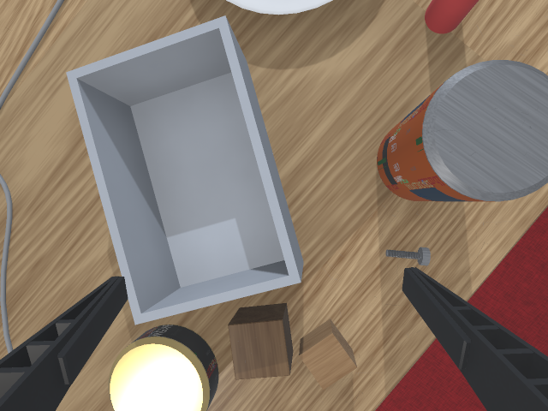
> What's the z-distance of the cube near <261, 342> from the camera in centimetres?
24.8 cm
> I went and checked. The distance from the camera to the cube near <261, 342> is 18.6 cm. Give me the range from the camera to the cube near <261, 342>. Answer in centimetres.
18.6 cm
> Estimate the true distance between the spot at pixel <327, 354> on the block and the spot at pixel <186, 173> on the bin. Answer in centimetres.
14 cm
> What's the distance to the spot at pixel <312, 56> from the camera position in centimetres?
21.1 cm
